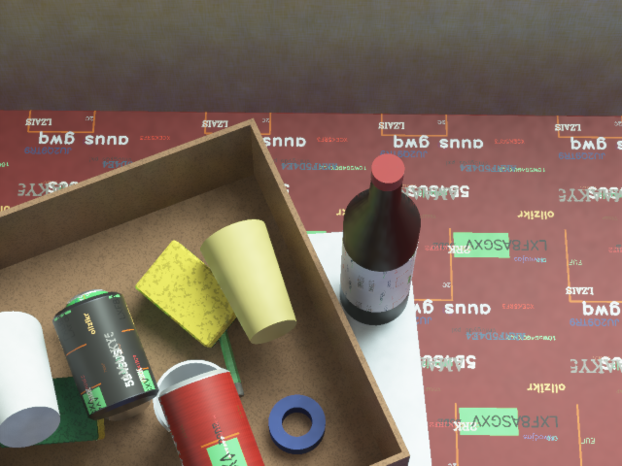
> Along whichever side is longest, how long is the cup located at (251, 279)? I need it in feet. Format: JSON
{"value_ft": 0.4}
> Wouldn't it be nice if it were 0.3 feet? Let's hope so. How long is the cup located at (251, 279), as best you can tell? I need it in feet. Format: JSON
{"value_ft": 0.4}
